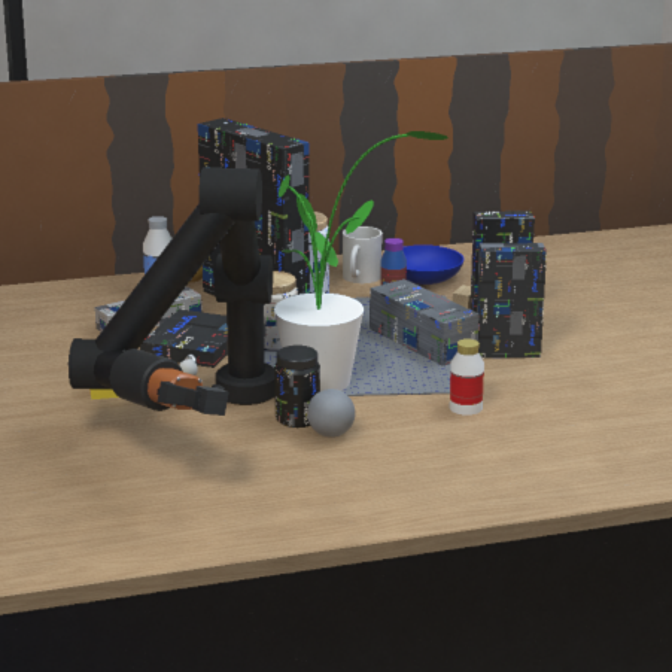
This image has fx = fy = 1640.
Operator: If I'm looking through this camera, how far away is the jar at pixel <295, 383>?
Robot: Looks like 2.27 meters.
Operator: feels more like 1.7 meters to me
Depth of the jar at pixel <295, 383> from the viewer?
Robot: 2.27 meters from the camera.
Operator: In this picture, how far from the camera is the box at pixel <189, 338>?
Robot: That's 2.52 meters.
